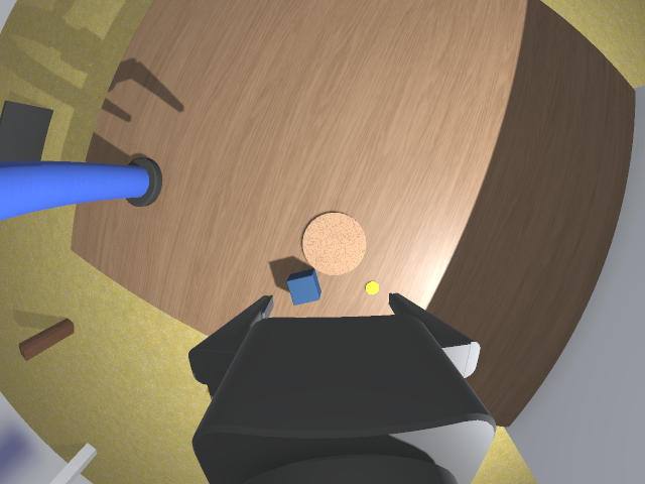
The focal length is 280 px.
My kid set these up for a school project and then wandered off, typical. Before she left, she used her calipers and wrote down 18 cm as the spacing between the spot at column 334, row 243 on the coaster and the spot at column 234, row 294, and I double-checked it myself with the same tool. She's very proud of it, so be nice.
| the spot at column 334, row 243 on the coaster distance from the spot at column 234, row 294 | 18 cm |
